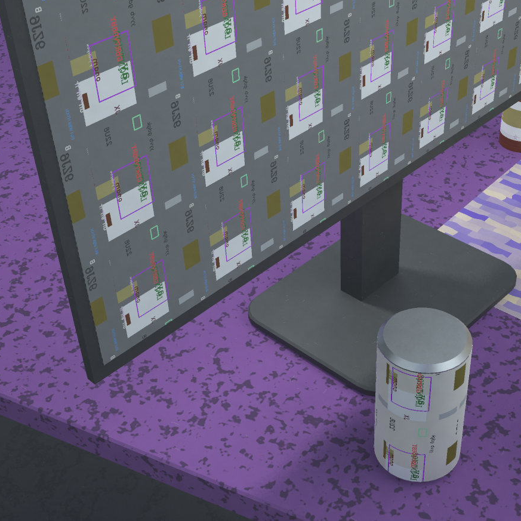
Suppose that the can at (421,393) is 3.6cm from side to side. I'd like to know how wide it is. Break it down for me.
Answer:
Actual size ~ 3.6 cm (given)
There's nothing to calculate: the width is 3.6 cm.
